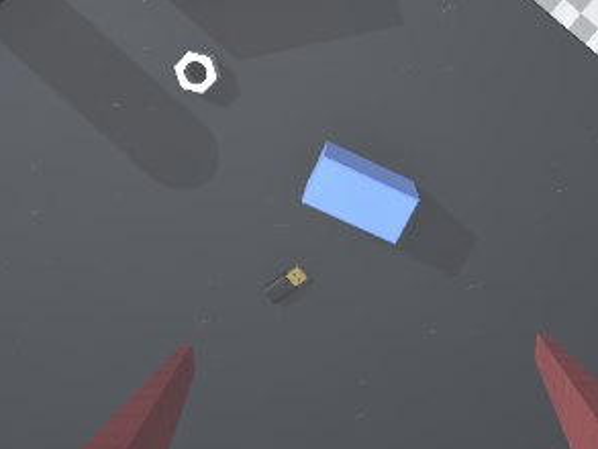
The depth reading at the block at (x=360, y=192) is 15.2 inches.
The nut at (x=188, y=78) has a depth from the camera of 16 inches.
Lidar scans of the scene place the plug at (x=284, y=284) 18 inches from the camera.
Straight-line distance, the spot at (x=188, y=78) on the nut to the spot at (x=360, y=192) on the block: 5.7 inches.
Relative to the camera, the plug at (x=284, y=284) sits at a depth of 18 inches.
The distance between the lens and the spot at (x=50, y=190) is 18 inches.
